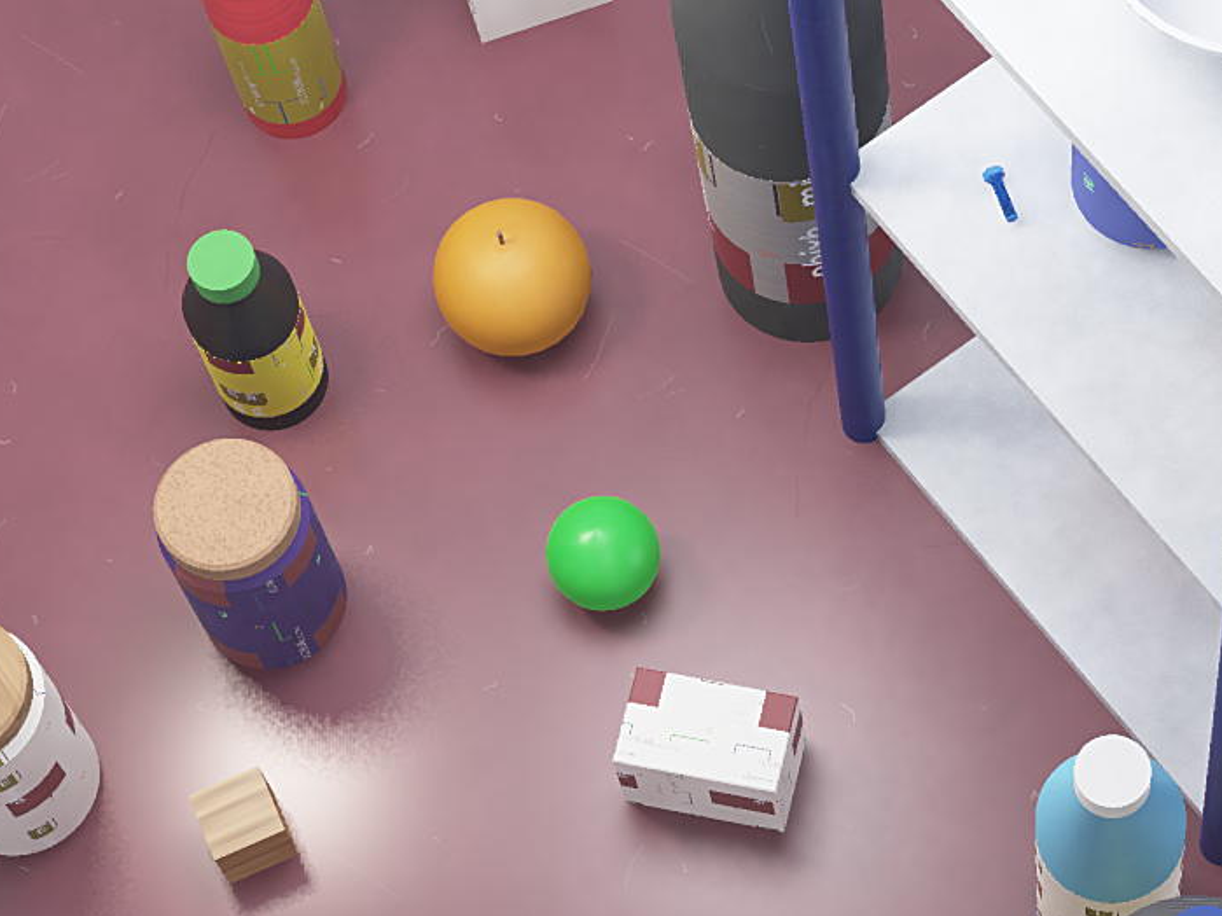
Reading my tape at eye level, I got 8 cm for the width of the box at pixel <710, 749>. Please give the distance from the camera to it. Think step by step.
True span = 8.0 cm, as given
Edges: (620, 731), (797, 765)
Span in the image = √((797 - 620)² + (765 - 731)²) = 180 px
Focal length ≈ 3700 px
Depth = focal length × true span / span in the image = 3700 × 8.0 / 180 = 164.4 cm
